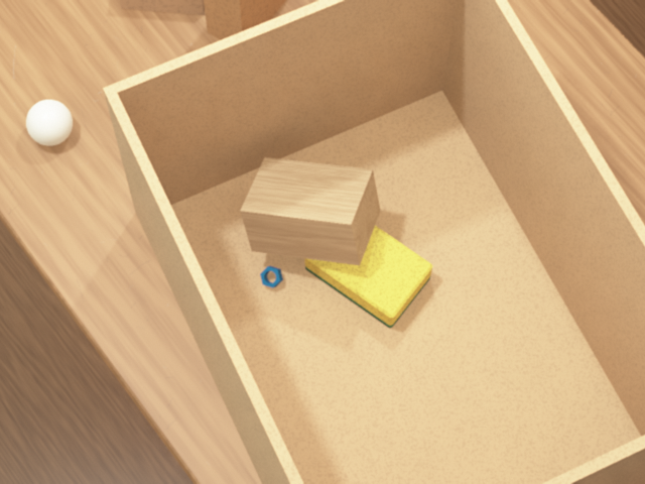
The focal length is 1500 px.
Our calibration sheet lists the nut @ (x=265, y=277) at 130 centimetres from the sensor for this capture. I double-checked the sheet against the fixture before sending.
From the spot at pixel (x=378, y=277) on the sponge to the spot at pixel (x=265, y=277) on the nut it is 9.9 centimetres.
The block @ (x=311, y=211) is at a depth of 123.6 centimetres.
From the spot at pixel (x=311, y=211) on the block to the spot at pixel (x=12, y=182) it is 29.3 centimetres.
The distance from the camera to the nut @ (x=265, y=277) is 130 centimetres.
